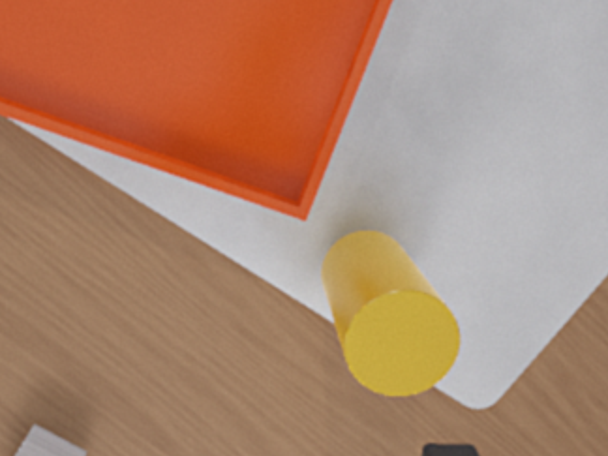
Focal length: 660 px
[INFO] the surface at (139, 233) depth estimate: 30.6cm
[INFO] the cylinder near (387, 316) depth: 23.7cm
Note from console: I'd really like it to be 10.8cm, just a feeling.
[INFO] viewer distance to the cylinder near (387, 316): 23.7cm
